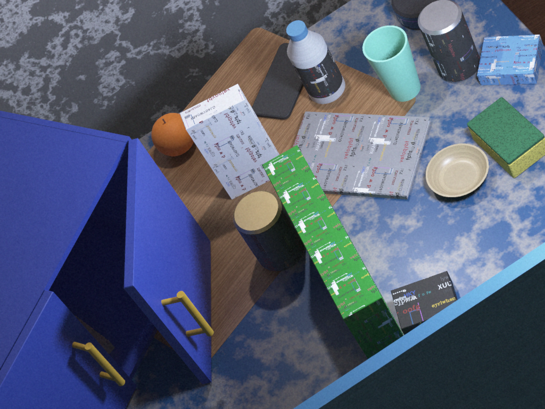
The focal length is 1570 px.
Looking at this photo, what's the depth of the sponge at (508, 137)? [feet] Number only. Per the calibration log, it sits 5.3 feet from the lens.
5.3
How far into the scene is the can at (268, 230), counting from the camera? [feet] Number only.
5.2
